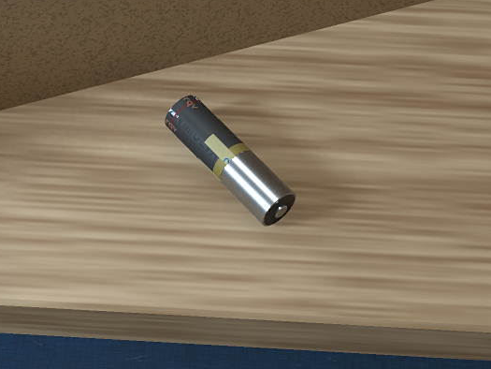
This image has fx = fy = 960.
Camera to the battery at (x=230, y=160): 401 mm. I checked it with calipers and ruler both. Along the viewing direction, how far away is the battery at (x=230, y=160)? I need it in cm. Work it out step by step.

Depth ≈ 40.1 cm (as stated)
Answer: 40.1 cm
